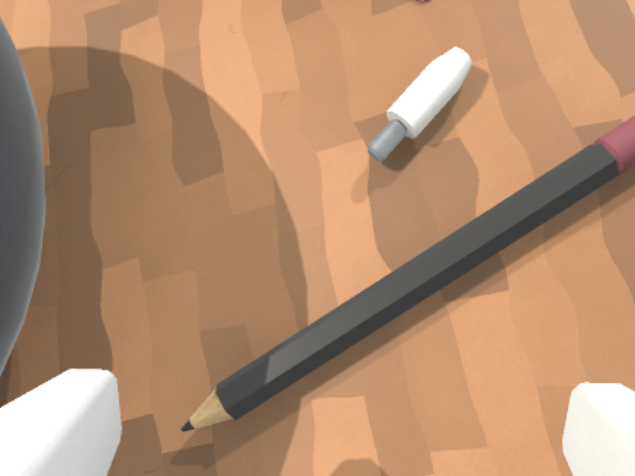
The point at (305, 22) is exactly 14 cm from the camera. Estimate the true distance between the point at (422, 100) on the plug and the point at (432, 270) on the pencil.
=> Around 3.4 cm.
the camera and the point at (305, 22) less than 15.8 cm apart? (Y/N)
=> Y.
